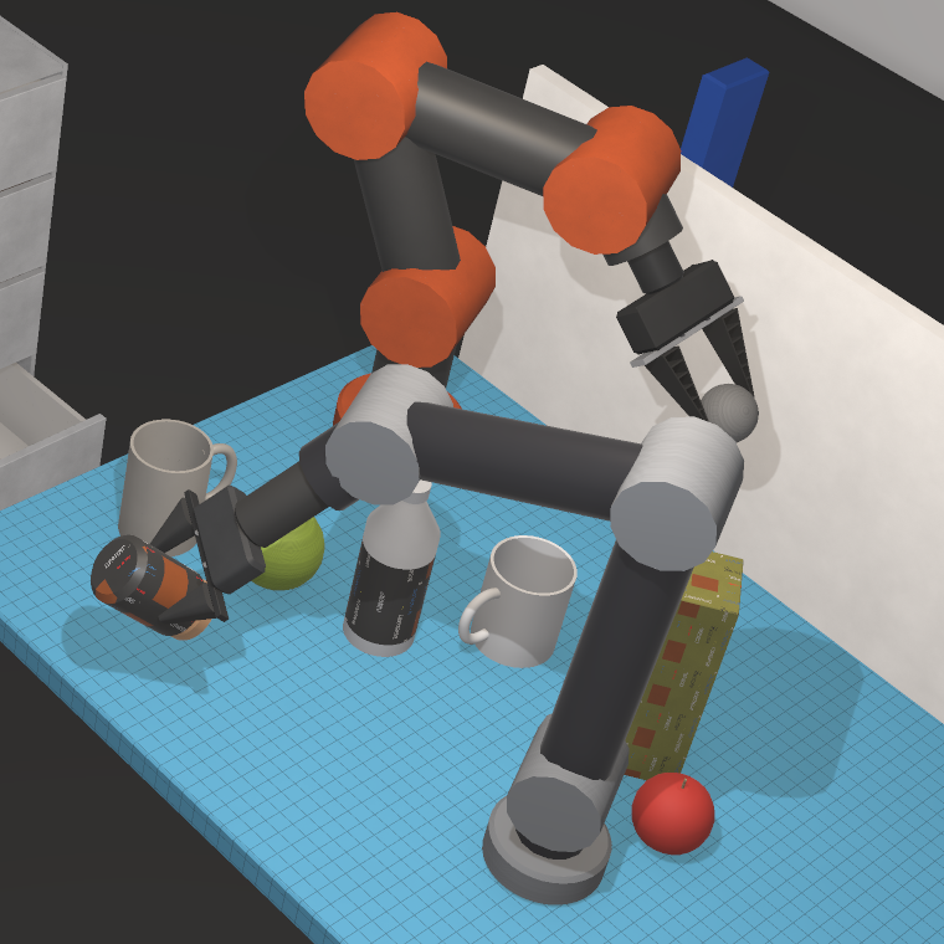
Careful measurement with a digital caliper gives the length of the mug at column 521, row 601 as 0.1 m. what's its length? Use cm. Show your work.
Actual size = 10.0 cm (given)
No estimate is needed, so the answer is 10.0 cm.
